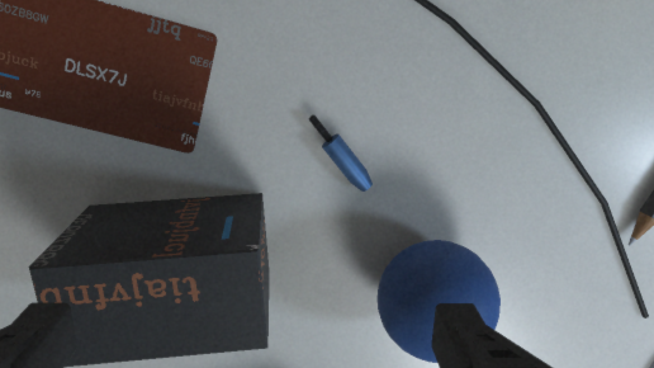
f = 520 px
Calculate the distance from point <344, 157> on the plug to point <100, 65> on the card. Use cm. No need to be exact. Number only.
11
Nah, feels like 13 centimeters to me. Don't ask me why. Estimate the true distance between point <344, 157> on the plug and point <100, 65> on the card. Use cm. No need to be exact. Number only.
11
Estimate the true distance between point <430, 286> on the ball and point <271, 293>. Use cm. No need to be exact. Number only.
9
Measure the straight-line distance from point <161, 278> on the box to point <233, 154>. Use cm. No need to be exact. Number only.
7
